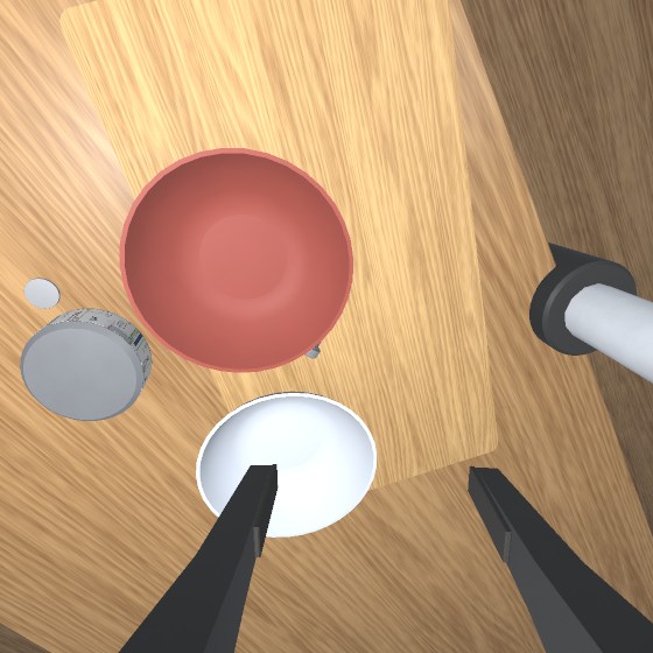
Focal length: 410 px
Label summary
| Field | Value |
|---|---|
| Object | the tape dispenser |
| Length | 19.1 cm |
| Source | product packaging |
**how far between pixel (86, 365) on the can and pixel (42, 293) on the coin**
The distance is about 6.6 cm.

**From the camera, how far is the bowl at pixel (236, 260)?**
I'd say 31.9 cm.

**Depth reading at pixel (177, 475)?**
39.4 cm, roughly.

